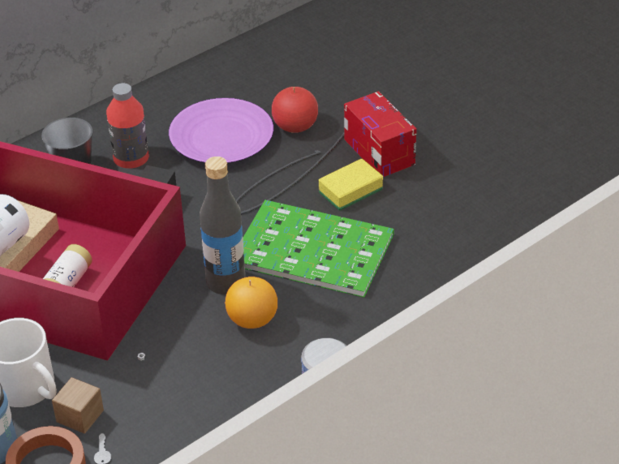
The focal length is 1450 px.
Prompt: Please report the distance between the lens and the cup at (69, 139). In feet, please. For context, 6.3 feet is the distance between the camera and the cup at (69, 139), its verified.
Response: 6.3 feet

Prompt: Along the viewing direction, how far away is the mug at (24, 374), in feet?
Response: 5.2 feet

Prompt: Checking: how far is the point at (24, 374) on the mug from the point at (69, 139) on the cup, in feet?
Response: 1.4 feet

